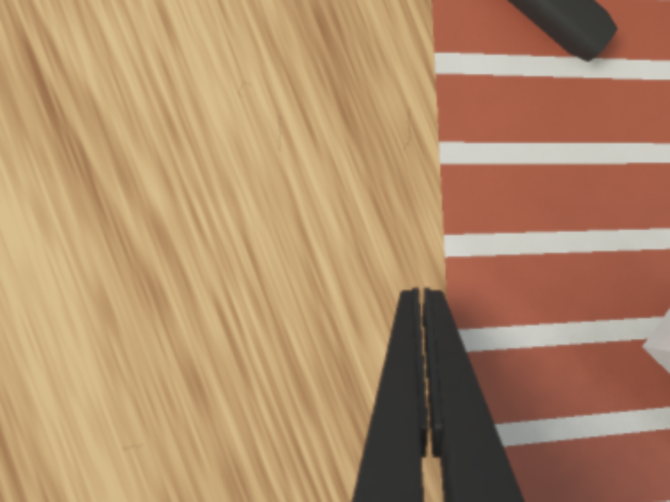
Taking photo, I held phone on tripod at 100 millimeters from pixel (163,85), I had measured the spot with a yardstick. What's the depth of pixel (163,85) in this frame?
100 millimeters

